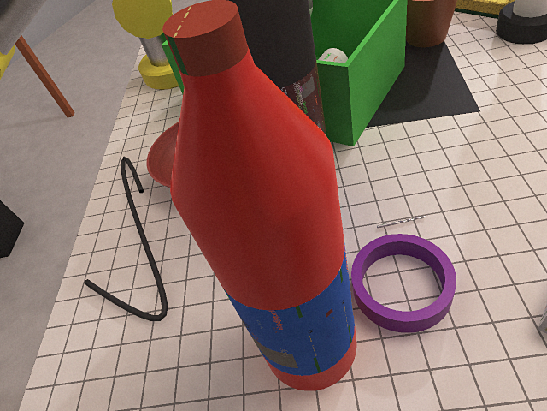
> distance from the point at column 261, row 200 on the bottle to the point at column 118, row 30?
The straight-line distance between the point at column 261, row 200 on the bottle and the point at column 118, row 30 is 307.4 centimetres.
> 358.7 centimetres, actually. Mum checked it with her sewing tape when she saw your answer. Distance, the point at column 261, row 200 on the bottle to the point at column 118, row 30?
Measured point to point, the point at column 261, row 200 on the bottle and the point at column 118, row 30 are 358.7 centimetres apart.
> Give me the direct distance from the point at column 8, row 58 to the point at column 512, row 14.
The straight-line distance between the point at column 8, row 58 and the point at column 512, row 14 is 97.1 centimetres.
